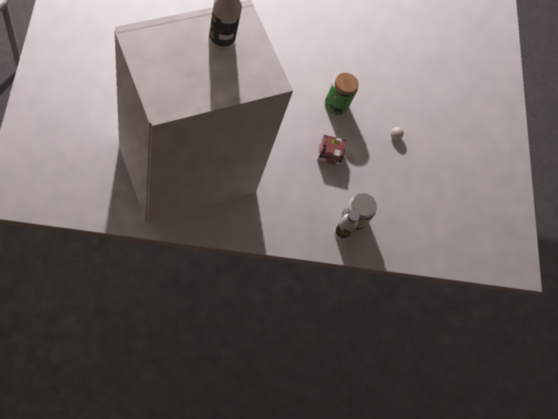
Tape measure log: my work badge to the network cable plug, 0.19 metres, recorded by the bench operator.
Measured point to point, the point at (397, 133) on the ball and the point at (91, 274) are 1.31 metres apart.
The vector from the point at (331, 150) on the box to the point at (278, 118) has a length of 0.44 metres.
